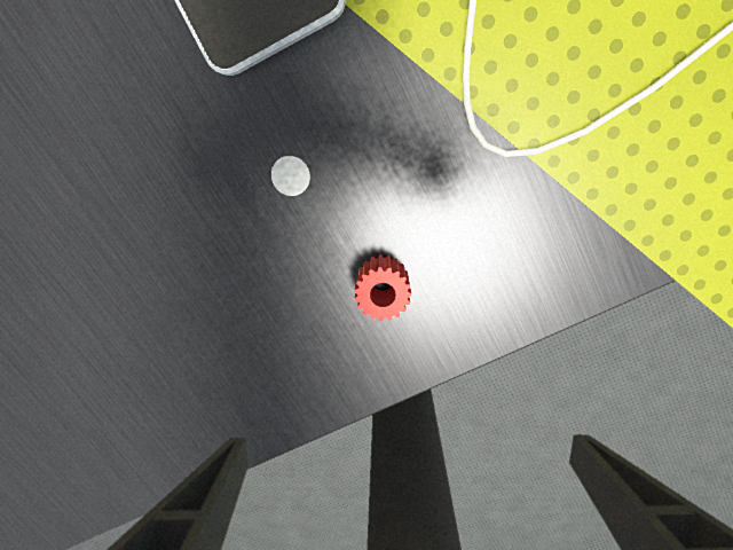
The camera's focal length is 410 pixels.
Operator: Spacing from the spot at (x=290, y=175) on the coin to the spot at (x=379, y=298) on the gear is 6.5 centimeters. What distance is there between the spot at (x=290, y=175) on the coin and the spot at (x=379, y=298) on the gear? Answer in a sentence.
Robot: From the spot at (x=290, y=175) on the coin to the spot at (x=379, y=298) on the gear it is 6.5 centimeters.
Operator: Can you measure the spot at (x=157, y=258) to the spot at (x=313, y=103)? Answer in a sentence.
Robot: Between the spot at (x=157, y=258) and the spot at (x=313, y=103), the distance is 10 centimeters.
